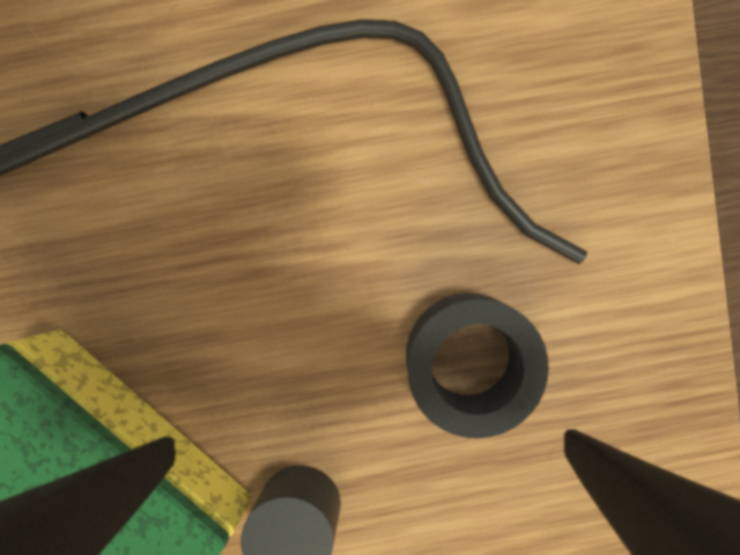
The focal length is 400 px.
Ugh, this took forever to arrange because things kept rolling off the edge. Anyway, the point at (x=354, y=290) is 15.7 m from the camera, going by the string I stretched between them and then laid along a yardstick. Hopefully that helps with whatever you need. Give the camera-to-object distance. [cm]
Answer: I think there's been a mix-up: it looks like 15.7cm, not 15.7 m.
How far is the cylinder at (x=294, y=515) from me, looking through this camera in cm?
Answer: around 14.3cm
